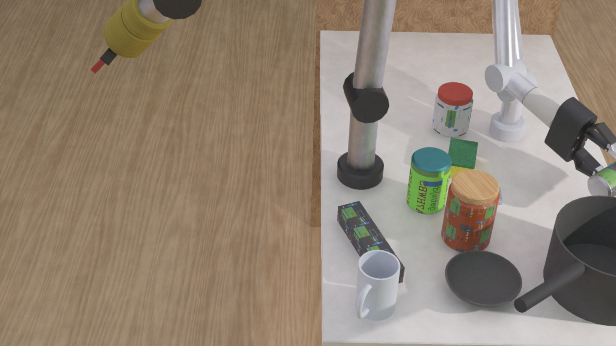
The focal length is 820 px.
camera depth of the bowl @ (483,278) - 142 cm
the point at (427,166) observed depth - 149 cm
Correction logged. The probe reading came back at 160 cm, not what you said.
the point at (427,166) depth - 160 cm
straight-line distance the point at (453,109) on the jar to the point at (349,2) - 53 cm
